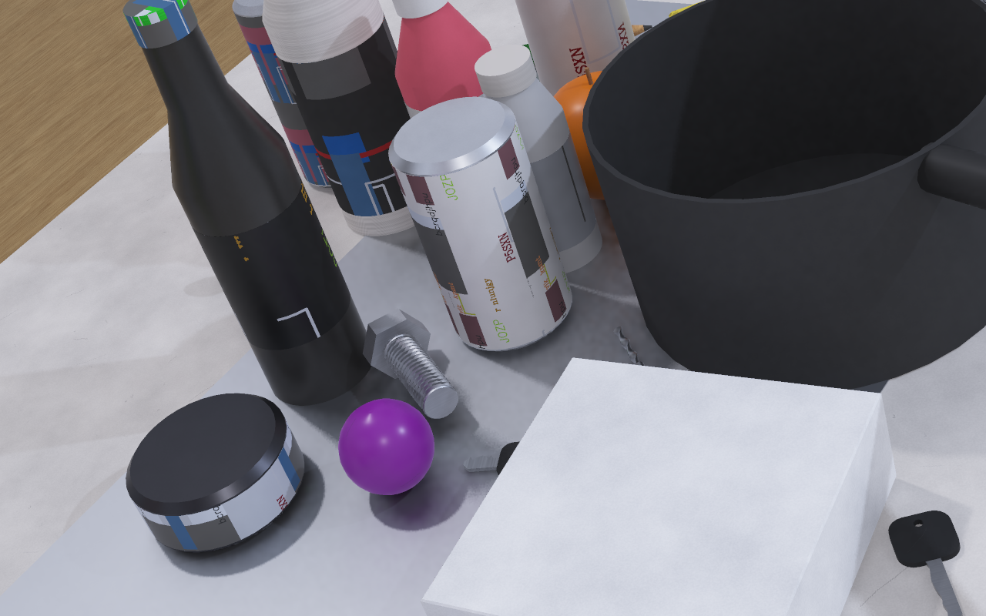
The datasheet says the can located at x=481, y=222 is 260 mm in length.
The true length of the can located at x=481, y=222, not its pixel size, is 260 mm.
